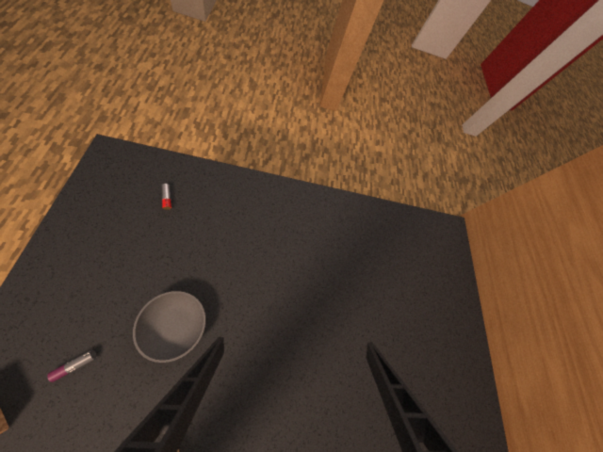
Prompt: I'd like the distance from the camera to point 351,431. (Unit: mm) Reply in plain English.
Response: I'd estimate 376mm.

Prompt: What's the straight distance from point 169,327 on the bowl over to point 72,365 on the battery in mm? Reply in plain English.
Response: Estimated: 122mm.

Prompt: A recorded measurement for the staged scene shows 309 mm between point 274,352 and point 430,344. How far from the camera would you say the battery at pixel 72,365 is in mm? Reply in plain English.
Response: The depth is 322mm.

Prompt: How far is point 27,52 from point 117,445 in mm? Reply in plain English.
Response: I get 1953mm.

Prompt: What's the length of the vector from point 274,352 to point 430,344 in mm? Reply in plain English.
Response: From what you told me, 309mm.

